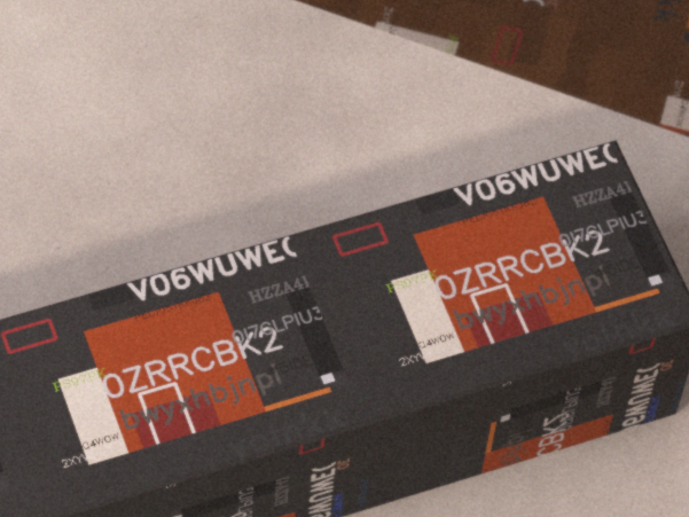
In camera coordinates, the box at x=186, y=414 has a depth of 0.587 m.
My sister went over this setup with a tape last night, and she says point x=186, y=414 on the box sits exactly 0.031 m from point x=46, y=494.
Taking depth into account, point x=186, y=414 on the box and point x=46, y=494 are 0.031 m apart.
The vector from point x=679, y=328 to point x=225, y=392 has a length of 0.089 m.
